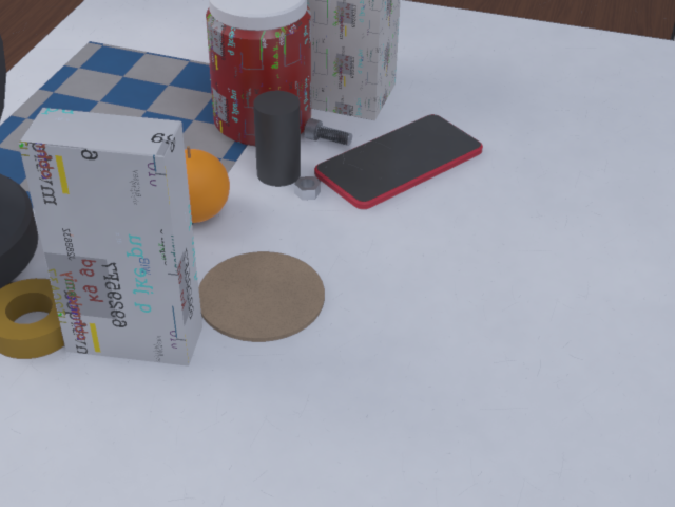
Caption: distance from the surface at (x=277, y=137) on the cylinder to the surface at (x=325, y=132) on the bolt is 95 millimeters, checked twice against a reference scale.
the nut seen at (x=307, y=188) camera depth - 942 millimeters
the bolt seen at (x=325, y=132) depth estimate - 1010 millimeters
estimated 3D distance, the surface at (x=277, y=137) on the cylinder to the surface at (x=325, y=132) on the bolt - 95 millimeters
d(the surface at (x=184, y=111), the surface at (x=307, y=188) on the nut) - 199 millimeters
